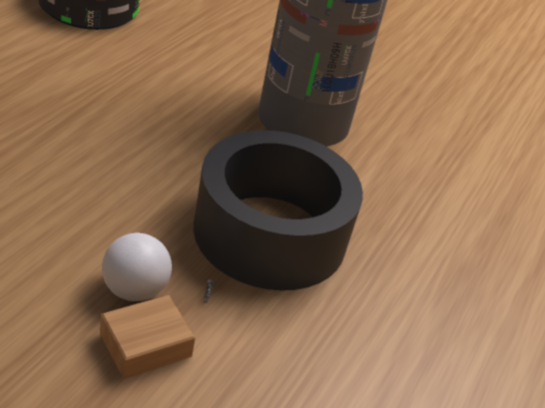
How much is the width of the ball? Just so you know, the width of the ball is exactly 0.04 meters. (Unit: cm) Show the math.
True size = 4.0 cm, as given
So the width is 4.0 cm.
